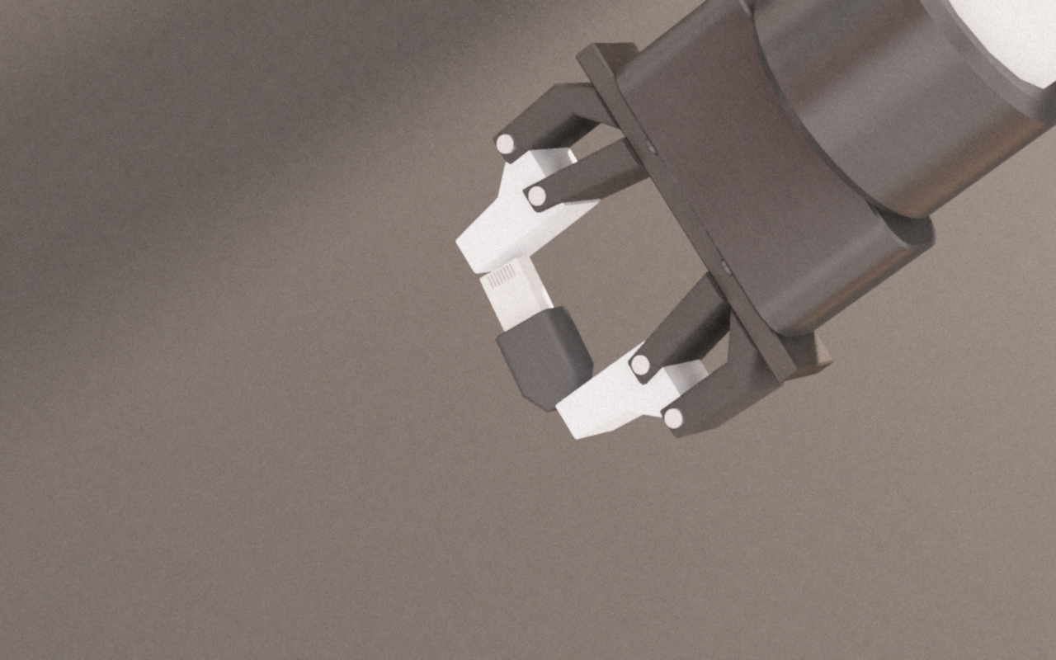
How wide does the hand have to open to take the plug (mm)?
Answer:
19
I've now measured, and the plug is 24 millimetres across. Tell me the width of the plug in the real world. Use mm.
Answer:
24
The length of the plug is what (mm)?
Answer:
46
